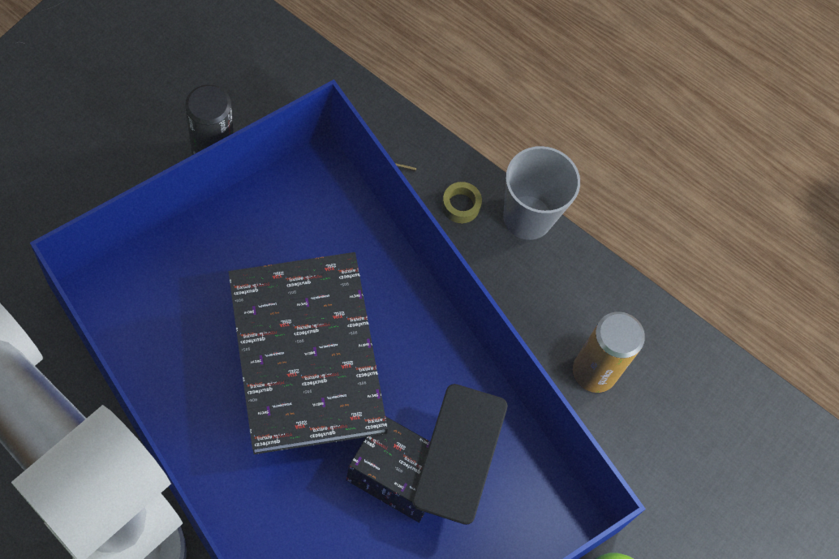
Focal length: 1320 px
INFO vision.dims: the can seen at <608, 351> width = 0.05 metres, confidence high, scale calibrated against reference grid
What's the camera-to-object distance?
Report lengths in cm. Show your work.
True size = 5.0 cm (given)
Endpoints: (588, 339), (627, 365)
Size in the image = √((627 - 588)² + (365 - 339)²) = 47 px
Depth = focal length × true size / size in the image = 1320 × 5.0 / 47 = 140.4 cm
